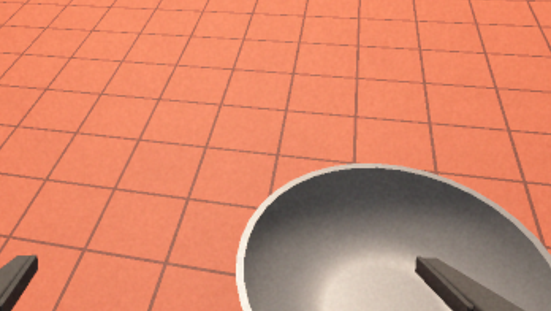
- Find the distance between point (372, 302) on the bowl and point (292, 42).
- It's about 8.9 in.
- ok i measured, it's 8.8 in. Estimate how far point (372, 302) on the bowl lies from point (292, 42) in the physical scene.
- That's given as 8.8 in.
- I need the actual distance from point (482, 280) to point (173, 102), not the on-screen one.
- 8 in
